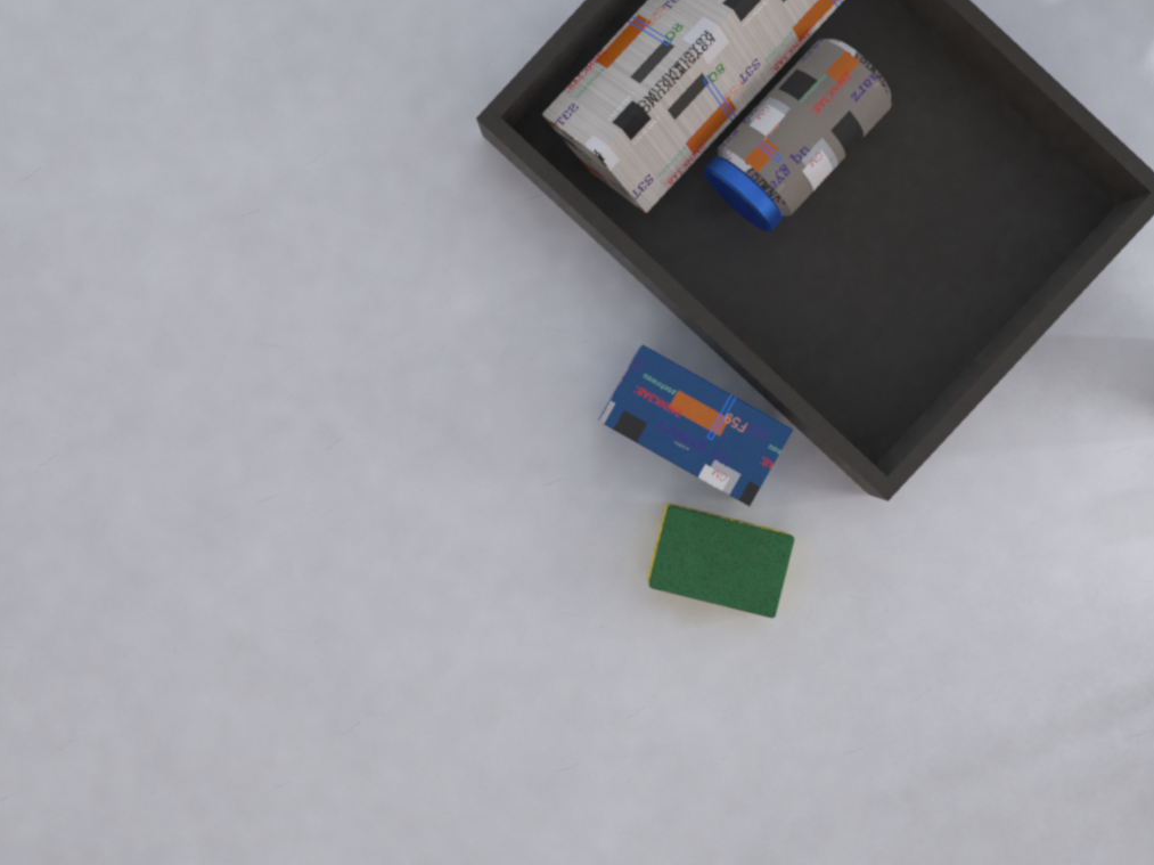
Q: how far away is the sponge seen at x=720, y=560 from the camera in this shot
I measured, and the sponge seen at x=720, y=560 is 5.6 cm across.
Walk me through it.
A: True size: about 5.6 cm (given)
Opposite edges: (710, 601), (730, 519)
Size in the image = sqrt((730 - 710)^2 + (601 - 519)^2) = 84 px
Focal length: about 1560 px
Depth = focal length * true size / size in the image = 1560 * 5.6 / 84 = 104.0 cm
